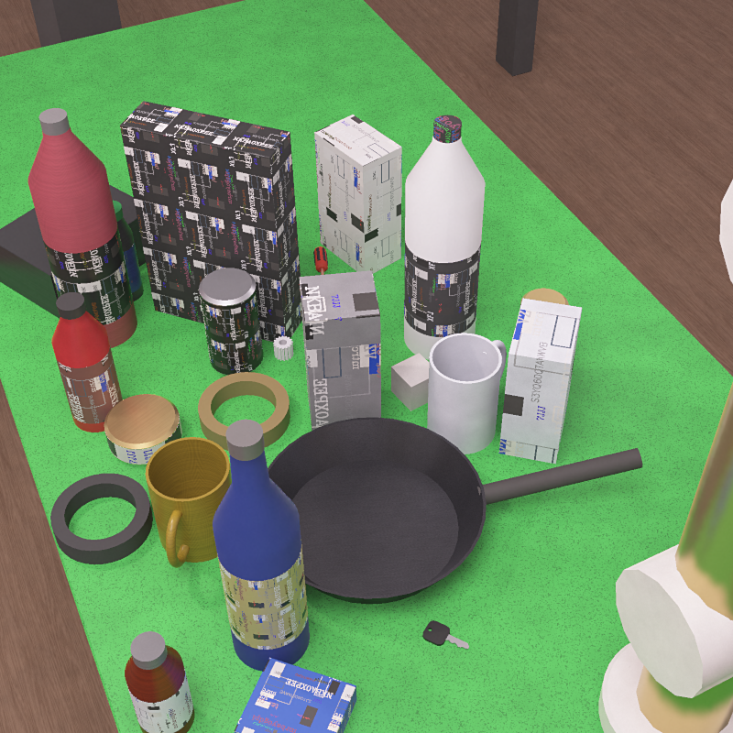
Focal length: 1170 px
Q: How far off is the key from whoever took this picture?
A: around 114.6 centimeters
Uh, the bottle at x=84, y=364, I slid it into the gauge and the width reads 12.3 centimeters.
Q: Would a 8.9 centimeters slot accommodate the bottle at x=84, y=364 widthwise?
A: nope
